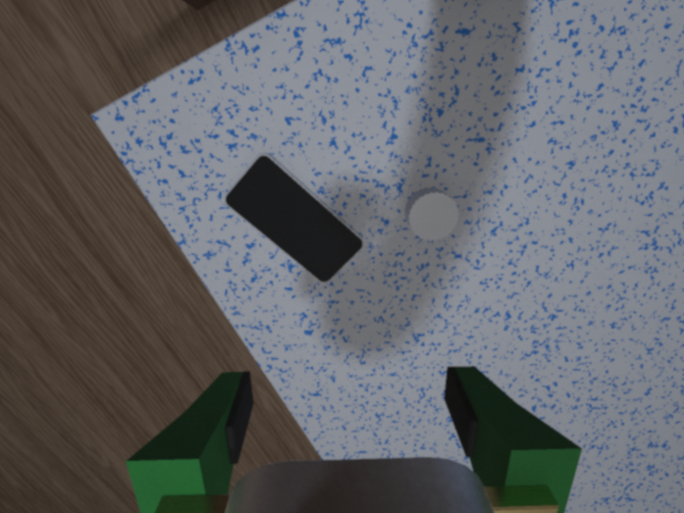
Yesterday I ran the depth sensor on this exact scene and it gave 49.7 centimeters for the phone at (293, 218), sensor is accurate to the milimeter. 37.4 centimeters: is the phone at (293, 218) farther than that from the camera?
yep
